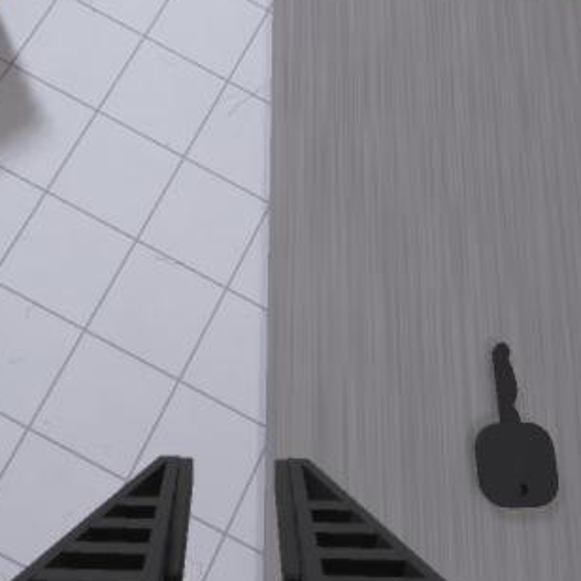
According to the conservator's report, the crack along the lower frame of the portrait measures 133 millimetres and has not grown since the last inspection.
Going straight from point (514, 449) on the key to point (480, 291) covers 56 millimetres.
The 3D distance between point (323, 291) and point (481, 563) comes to 104 millimetres.
